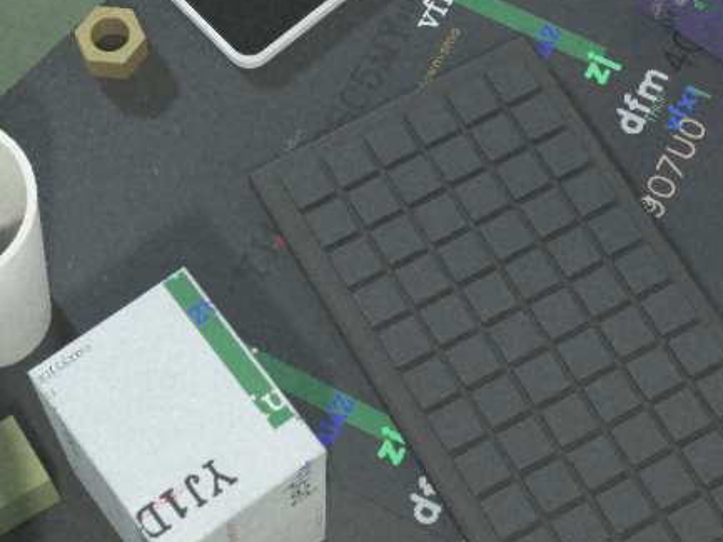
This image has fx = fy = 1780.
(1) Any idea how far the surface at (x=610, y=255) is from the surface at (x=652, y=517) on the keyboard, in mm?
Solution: 105 millimeters
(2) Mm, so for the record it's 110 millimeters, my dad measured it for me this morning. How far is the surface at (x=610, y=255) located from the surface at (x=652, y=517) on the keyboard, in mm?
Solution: 110 millimeters
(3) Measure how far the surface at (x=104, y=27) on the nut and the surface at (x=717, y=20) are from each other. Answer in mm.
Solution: 264 millimeters
